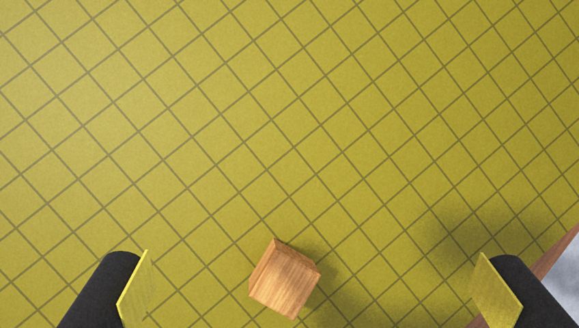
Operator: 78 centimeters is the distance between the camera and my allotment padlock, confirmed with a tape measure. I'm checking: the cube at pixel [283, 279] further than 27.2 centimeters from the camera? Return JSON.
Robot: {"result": false}
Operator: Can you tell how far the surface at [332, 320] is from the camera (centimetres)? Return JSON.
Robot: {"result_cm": 23.2}
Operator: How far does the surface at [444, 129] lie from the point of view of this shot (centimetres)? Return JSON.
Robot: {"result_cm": 23.8}
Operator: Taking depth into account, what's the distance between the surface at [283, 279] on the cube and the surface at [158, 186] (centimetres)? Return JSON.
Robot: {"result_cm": 9.9}
